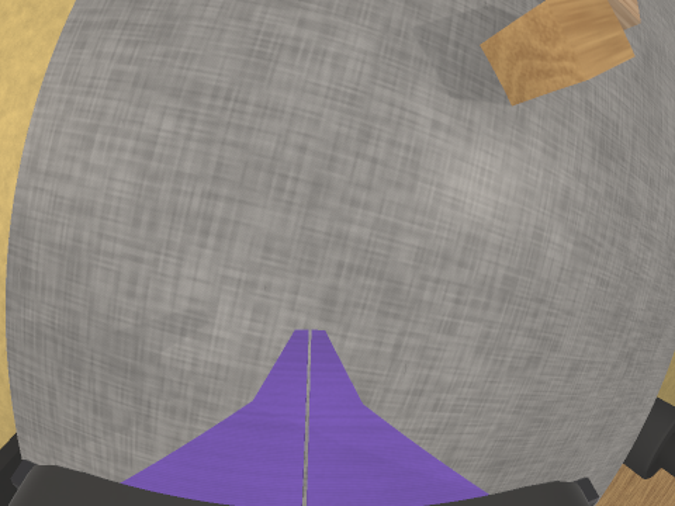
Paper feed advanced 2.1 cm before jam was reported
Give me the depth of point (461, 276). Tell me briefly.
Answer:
Estimated at 16 cm.
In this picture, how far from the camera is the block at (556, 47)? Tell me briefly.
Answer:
I'd estimate 10.7 cm.
